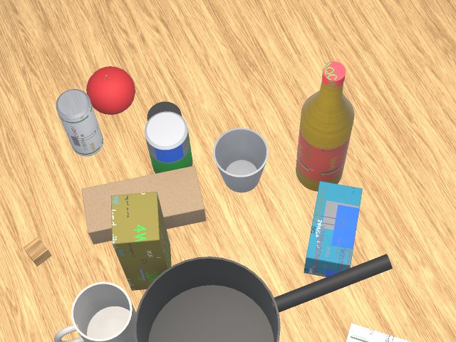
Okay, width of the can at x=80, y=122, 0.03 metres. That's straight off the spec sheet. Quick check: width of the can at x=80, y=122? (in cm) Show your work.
Real size = 3.0 cm (as stated)
There's nothing to calculate: the width is 3.0 cm.
